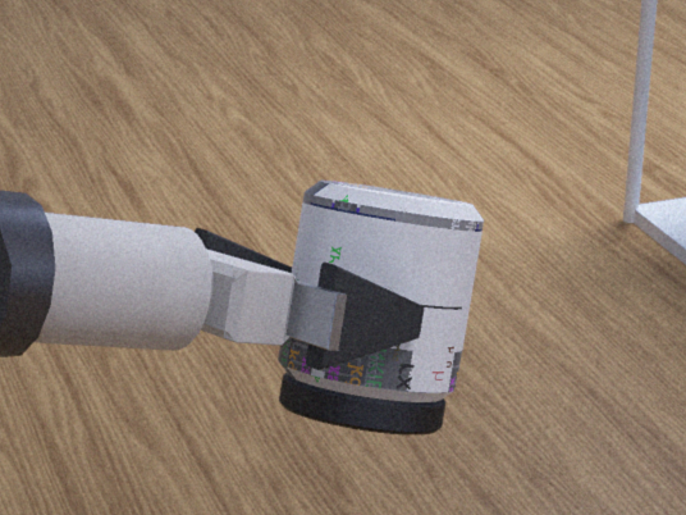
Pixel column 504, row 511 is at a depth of 115 cm.
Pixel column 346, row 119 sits 176 cm from the camera.
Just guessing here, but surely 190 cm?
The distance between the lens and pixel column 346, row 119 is 176 cm.
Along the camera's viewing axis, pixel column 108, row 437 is 122 cm out.
